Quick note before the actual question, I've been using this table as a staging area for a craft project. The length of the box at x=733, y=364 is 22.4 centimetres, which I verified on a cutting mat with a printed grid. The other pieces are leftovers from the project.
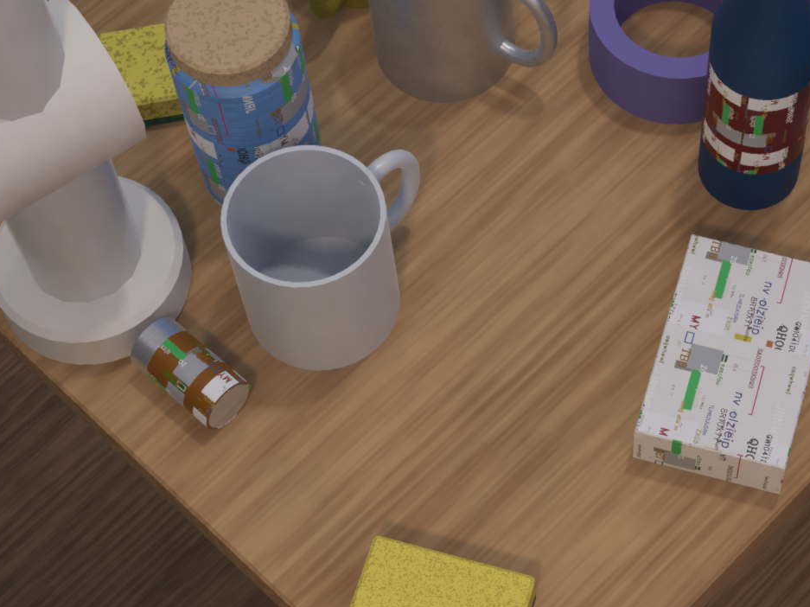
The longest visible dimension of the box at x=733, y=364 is 22.4 centimetres.
